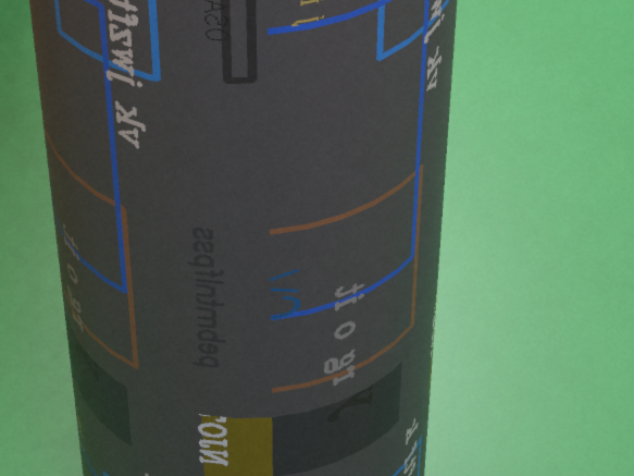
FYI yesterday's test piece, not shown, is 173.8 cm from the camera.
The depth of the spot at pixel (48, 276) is 36.5 cm.
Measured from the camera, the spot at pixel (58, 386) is 34.5 cm away.
